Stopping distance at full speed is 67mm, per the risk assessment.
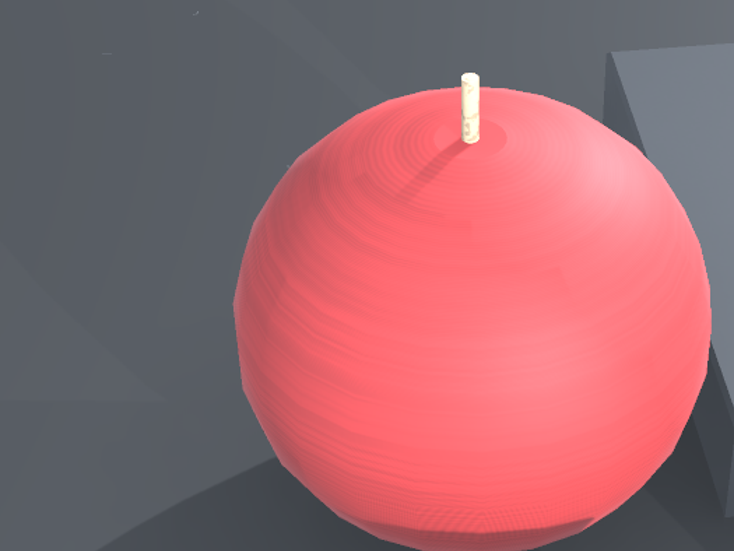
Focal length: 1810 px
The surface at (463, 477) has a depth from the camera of 250mm.
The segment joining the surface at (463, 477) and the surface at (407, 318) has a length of 24mm.
